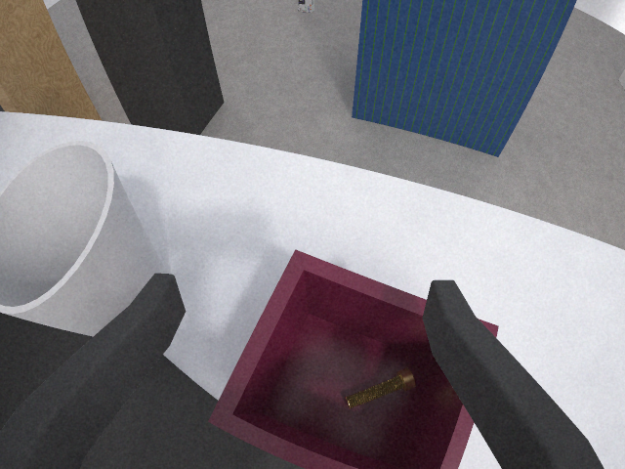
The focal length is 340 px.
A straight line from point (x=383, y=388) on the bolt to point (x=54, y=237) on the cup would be 0.21 m long.
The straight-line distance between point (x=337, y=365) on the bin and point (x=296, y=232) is 0.093 m.
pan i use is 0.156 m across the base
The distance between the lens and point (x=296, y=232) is 0.228 m.
